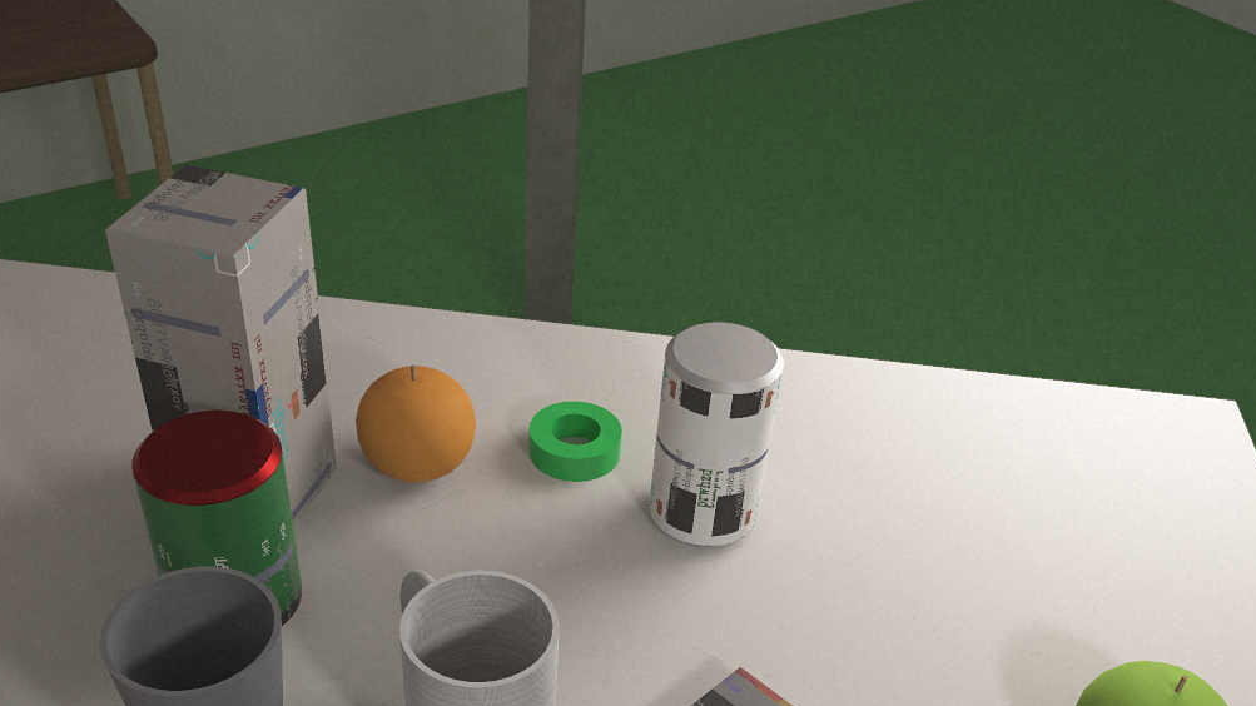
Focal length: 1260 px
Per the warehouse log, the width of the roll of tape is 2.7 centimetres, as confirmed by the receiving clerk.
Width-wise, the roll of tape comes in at 2.7 centimetres.
